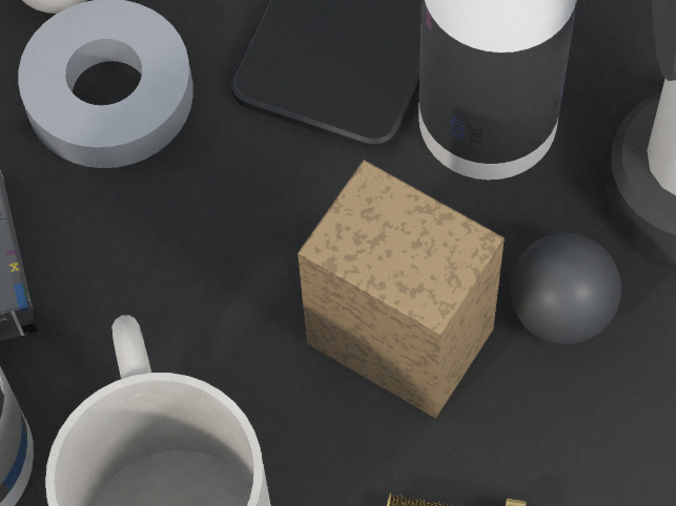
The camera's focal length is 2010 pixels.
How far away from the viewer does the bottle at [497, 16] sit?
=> 28.4 inches, roughly.
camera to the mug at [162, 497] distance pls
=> Roughly 30.8 inches from the viewpoint.
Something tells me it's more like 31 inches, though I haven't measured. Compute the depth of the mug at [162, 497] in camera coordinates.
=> The depth is 30.8 inches.
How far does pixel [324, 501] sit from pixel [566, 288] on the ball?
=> I'd say 4.9 inches.
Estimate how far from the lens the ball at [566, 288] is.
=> Approximately 30.4 inches.
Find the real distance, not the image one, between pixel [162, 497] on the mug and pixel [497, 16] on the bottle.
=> They're about 8.9 inches apart.
